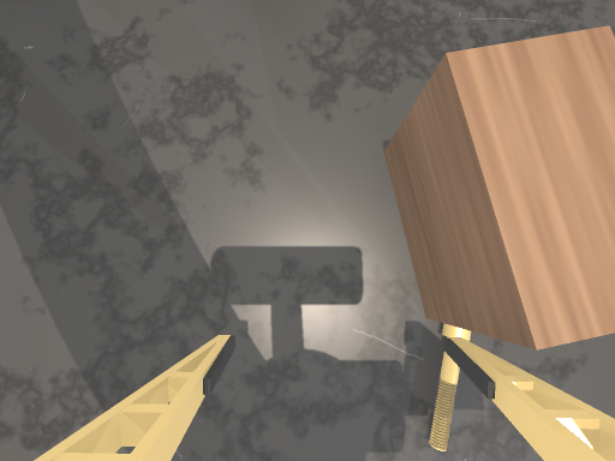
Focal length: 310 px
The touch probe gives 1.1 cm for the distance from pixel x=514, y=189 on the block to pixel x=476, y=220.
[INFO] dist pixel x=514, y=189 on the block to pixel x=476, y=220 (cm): 1.1
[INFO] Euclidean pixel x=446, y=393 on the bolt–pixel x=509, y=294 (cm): 6.2
